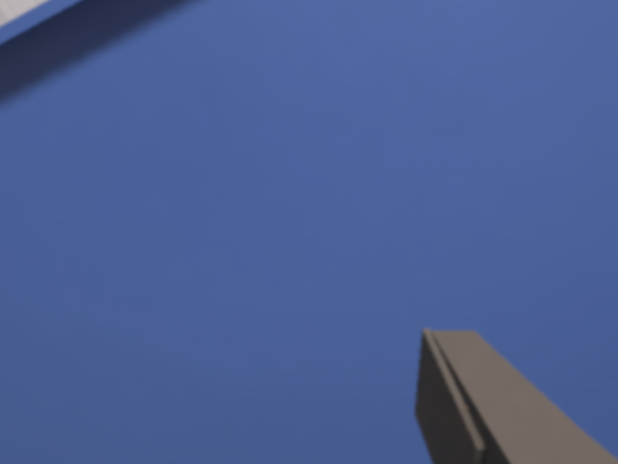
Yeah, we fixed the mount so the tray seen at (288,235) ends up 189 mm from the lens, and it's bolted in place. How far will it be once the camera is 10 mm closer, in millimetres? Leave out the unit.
179
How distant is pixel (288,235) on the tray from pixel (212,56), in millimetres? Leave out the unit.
45
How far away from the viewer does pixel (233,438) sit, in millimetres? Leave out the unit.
205
